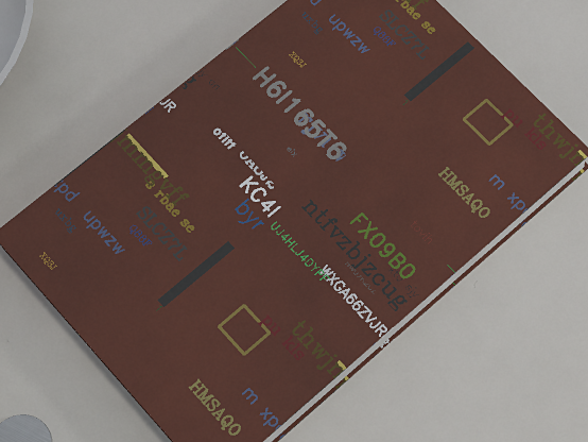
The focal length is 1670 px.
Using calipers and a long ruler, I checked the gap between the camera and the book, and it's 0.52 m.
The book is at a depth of 0.52 m.
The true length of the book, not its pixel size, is 0.156 m.
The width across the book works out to 0.107 m.
